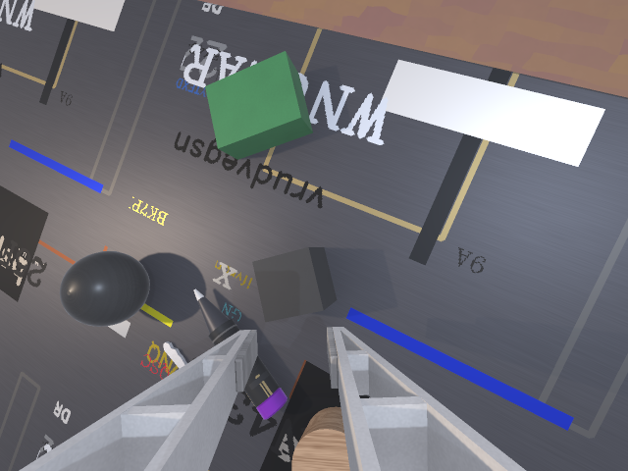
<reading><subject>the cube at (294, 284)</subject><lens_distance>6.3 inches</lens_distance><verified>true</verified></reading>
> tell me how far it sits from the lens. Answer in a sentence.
No need to estimate: it's 6.3 inches.
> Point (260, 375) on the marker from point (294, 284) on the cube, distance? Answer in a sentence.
I get 2.7 inches.
